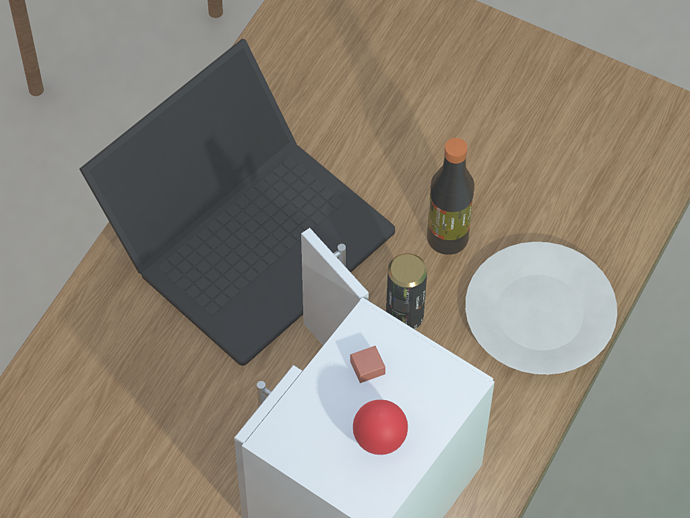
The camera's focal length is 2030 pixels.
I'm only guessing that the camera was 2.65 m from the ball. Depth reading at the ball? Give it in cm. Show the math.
Real size ≈ 6.5 cm
Edge pixels: (353, 430), (407, 423)
Size in pixels = √((407 - 353)² + (430 - 423)²) = 54 px
Distance from the camera = focal length × real size / size in pixels = 2030 × 6.5 / 54 = 244.4 cm
